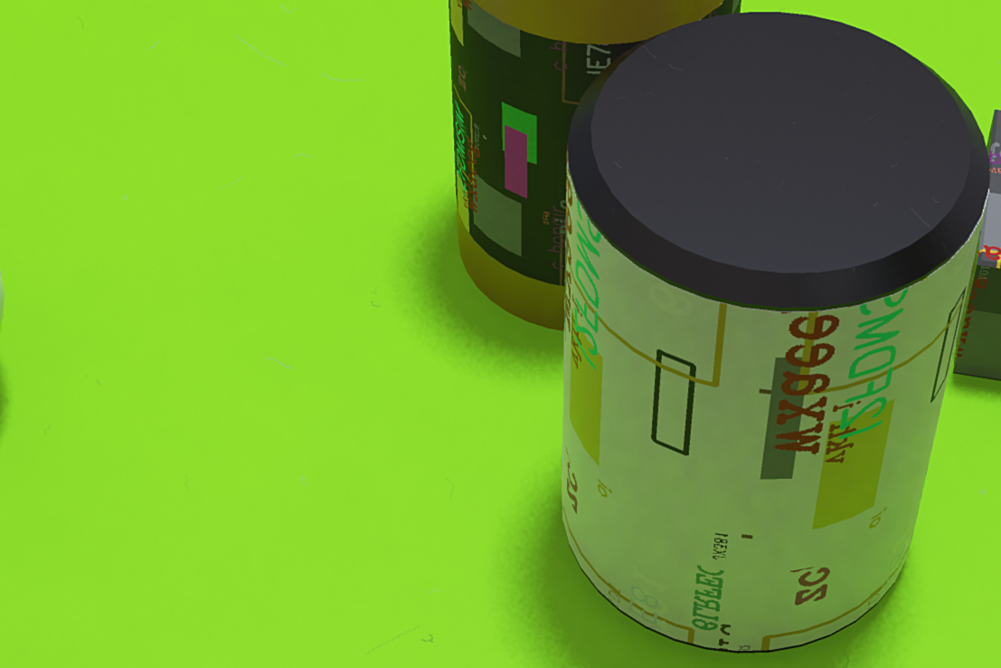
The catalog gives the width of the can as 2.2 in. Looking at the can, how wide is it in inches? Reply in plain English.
Based on your figure, 2.2 in.
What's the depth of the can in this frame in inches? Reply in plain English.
The camera is 11 in from the can.
